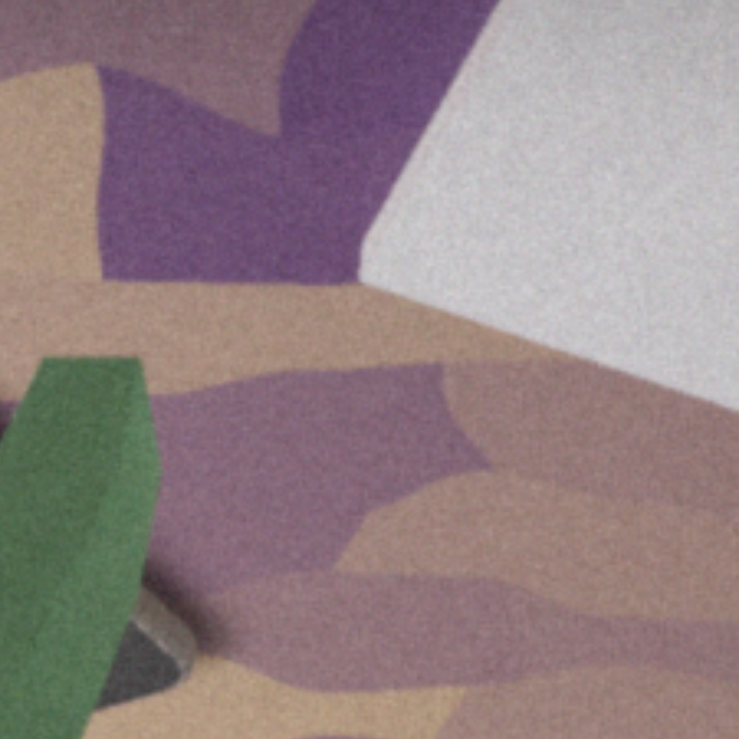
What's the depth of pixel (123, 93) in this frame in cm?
~21.3 centimetres
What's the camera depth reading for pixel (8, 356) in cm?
~25.4 centimetres
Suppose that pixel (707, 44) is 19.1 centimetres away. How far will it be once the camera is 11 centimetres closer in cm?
8.1 centimetres
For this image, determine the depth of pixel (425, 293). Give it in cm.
~22.6 centimetres
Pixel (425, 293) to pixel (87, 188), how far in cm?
~5.4 centimetres
